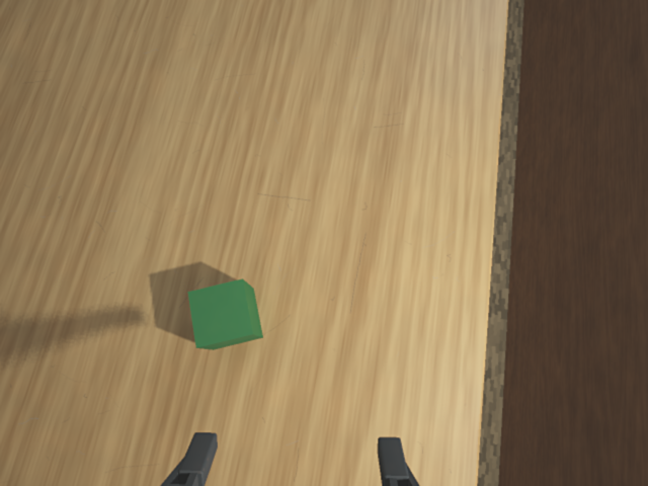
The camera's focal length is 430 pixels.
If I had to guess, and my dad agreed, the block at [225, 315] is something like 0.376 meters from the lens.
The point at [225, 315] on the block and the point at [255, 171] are 0.129 meters apart.
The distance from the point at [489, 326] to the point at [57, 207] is 1.082 meters.
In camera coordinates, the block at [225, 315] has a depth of 0.284 meters.
